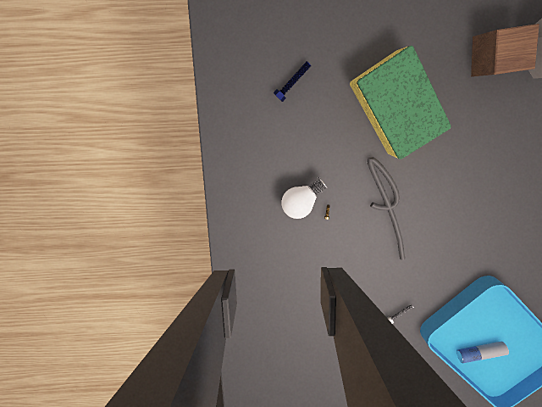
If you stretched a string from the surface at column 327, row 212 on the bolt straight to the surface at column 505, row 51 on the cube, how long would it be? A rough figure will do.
25 cm.

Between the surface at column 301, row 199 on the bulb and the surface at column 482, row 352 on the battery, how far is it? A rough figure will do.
35 cm.

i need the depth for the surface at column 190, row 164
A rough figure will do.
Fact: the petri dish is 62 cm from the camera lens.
101 cm.

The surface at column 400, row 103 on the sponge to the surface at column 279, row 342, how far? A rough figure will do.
35 cm.

